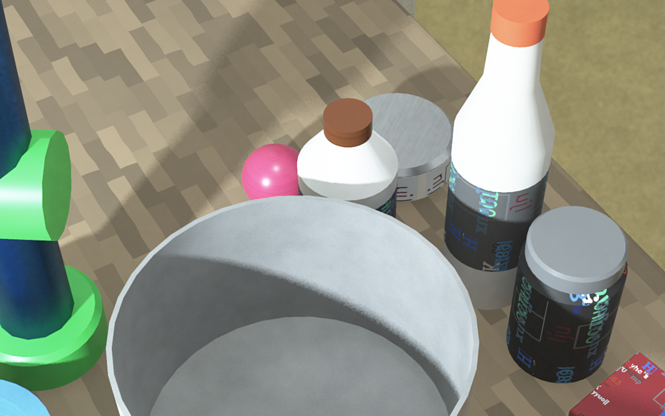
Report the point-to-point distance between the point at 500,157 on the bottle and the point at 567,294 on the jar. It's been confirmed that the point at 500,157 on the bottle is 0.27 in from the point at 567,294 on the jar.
About 3.5 in, going by the photo. Is 0.27 in a typo?
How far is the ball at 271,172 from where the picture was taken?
~33.2 in.
